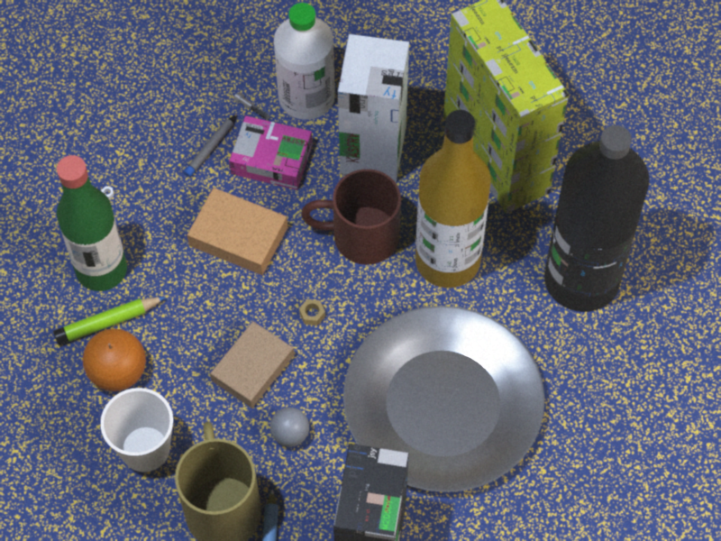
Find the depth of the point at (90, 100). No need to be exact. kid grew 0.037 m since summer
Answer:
2.1 m, roughly.
